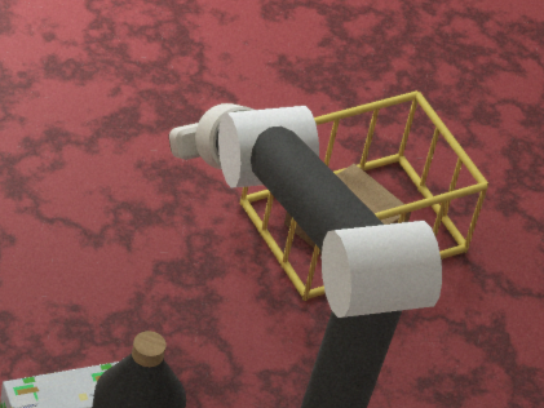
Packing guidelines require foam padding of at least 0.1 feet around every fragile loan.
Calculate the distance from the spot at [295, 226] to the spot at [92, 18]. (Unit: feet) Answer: ~1.5 feet
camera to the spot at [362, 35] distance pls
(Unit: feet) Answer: ~9.6 feet
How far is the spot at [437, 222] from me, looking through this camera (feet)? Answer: ~8.6 feet
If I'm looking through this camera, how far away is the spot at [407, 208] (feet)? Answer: ~8.5 feet
